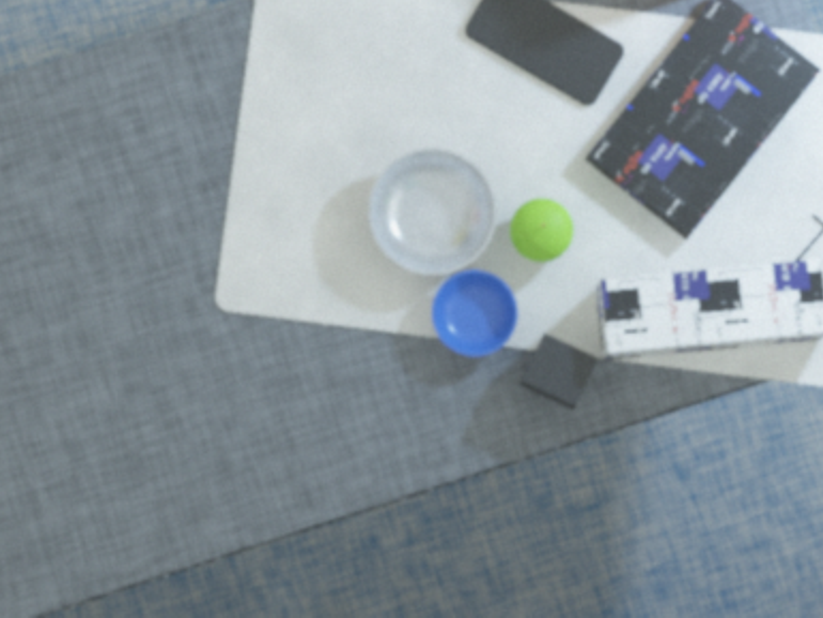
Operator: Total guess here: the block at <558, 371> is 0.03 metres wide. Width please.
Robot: 0.05 metres
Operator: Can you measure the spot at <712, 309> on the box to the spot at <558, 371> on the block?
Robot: 0.16 metres
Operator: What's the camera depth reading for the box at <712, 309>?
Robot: 3.45 metres
